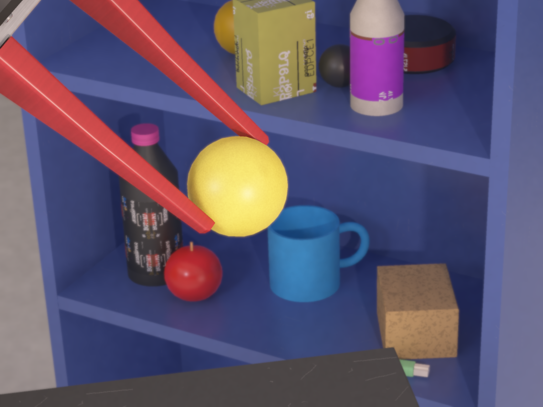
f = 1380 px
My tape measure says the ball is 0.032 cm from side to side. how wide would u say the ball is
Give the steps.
0.032 cm can't be right, so I'll go by the picture.
Depth ~ 57.8 cm
Edges: (203, 211), (277, 157)
Apparent size = sqrt((277 - 203)**2 + (211 - 157)**2) = 92 px
Physical size = depth * apparent size / focal length = 57.8 * 92 / 1380 = 3.9 cm
